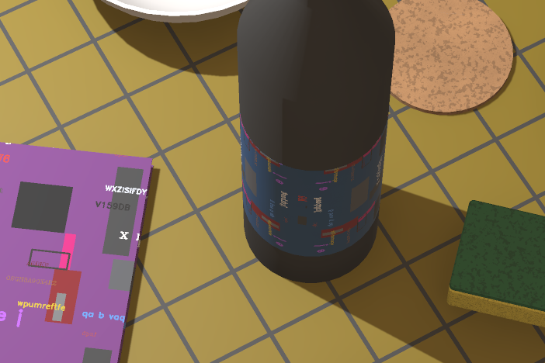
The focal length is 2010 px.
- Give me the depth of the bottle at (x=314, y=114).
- 1104 mm
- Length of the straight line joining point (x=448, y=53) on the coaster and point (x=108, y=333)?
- 308 mm
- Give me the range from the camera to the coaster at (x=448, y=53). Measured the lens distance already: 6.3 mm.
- That 6.3 mm doesn't fit this picture. I'd estimate 1375 mm.
